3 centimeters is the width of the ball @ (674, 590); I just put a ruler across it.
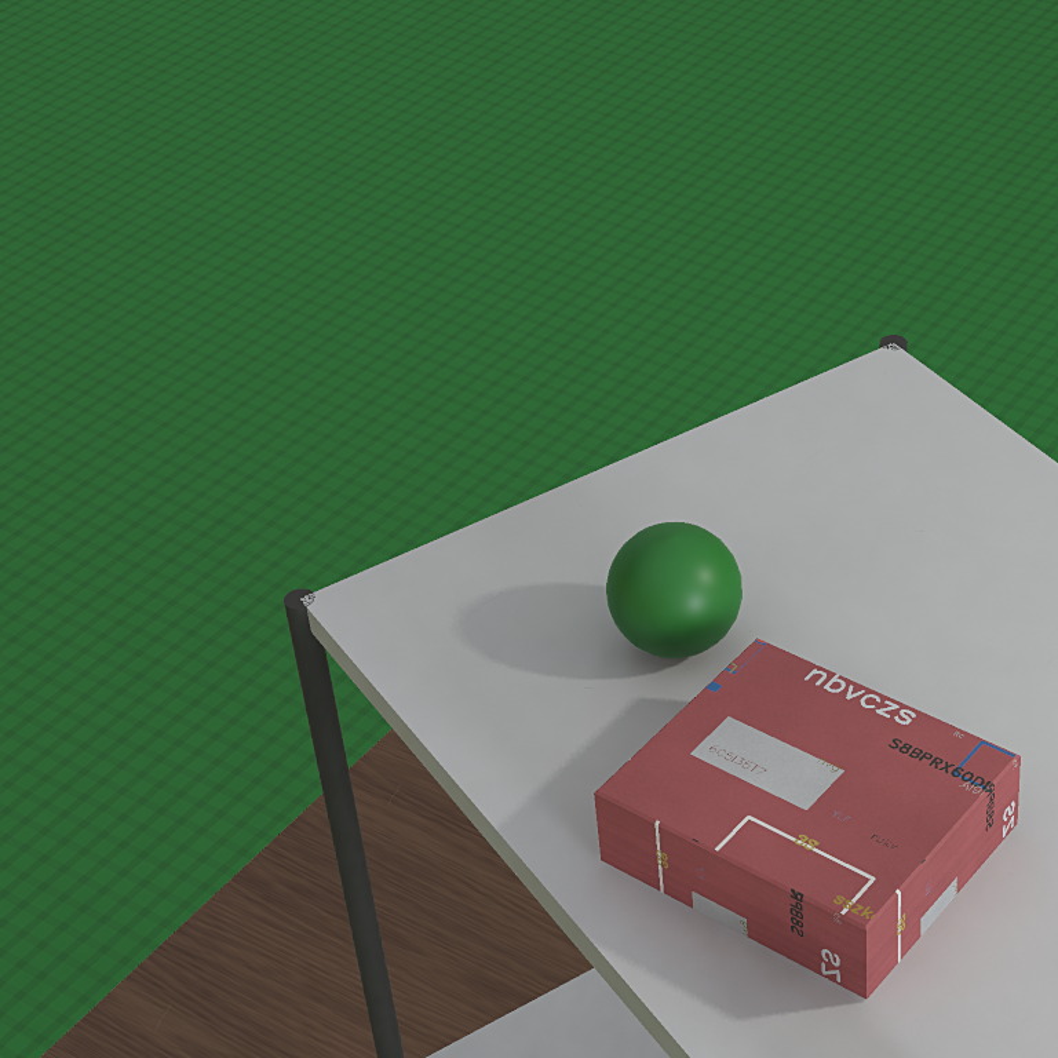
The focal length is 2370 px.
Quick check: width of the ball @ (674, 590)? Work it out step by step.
Real size = 3.0 cm (given)
So the width is 3.0 cm.
